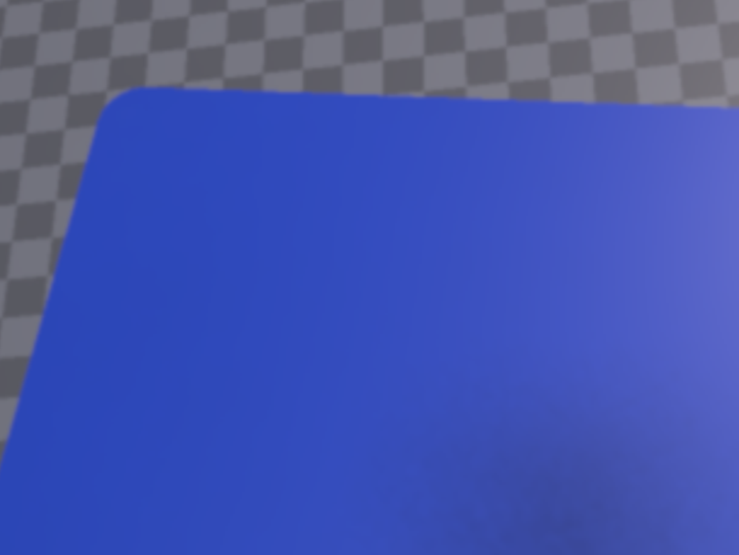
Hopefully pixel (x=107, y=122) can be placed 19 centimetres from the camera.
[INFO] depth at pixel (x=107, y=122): 41 centimetres.
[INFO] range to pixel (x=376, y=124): 39 centimetres.
